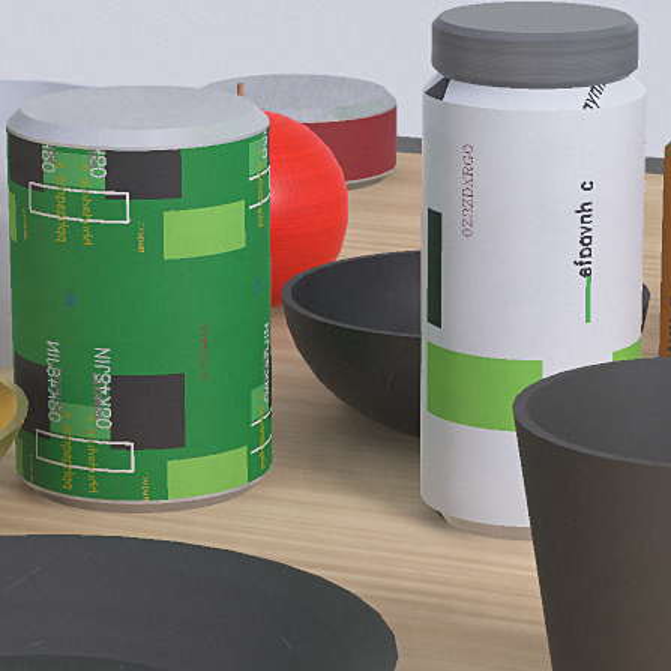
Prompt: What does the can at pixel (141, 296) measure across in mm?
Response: 73

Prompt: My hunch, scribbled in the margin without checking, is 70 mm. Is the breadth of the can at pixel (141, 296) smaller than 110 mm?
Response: Yes.

